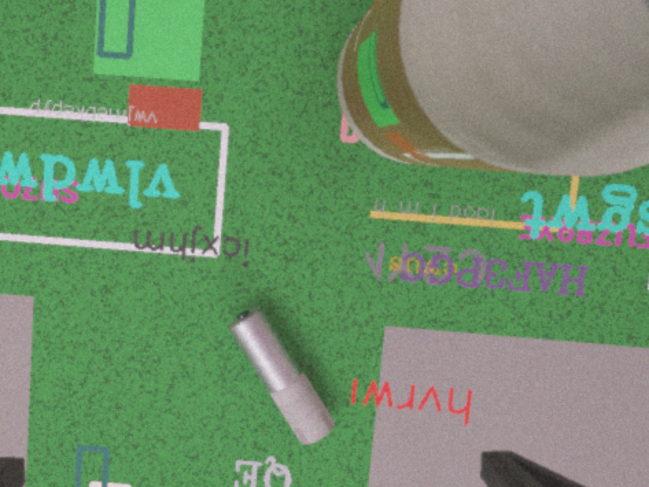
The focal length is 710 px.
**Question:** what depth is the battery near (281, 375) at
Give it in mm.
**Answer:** 245

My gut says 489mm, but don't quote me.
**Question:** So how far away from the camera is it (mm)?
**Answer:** 245

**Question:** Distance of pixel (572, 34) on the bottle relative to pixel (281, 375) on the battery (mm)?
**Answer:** 168

